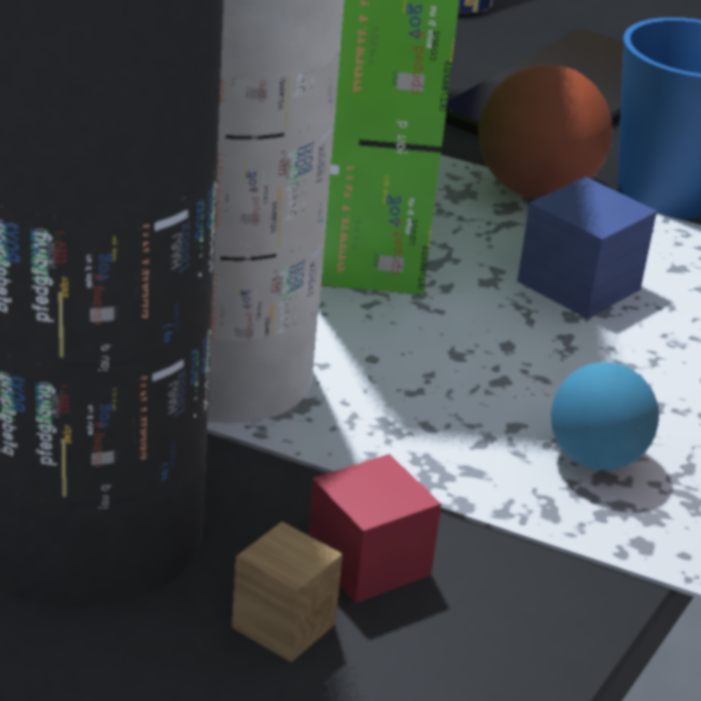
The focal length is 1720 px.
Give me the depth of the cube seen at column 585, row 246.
approx. 30.3 inches
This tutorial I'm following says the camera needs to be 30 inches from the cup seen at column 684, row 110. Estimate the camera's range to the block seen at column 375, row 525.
approx. 23.5 inches
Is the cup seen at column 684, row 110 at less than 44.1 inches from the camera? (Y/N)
Y
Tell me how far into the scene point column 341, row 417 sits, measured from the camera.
approx. 27.7 inches
